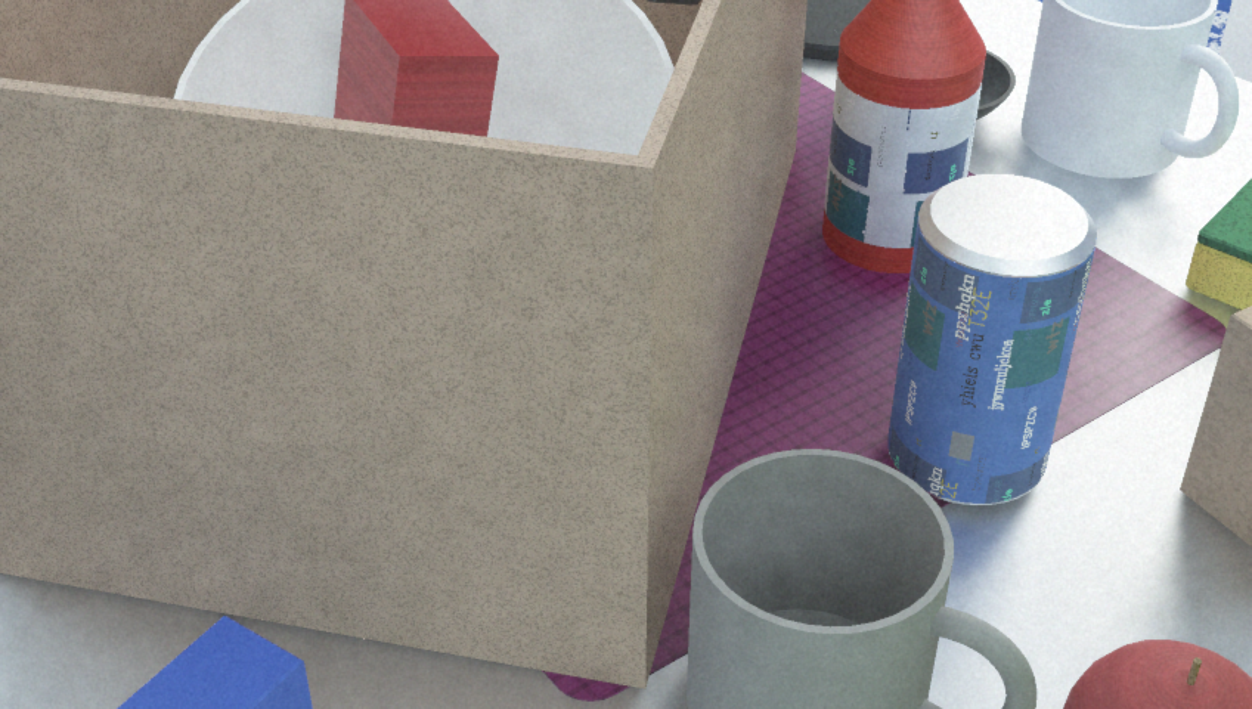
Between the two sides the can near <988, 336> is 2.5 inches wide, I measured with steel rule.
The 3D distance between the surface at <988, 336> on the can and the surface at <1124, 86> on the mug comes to 11.1 inches.
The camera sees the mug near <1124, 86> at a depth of 32.5 inches.
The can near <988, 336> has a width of 2.5 inches.
